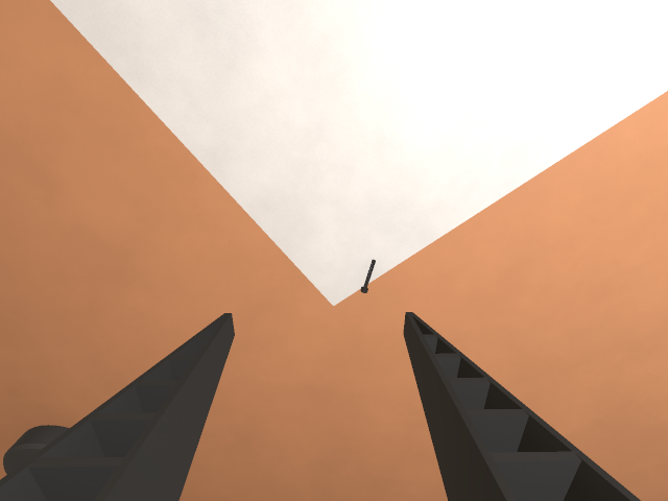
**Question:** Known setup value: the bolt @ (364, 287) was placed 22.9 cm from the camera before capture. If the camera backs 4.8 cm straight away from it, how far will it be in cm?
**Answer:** 27.7

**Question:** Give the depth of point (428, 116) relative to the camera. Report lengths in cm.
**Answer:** 18.5

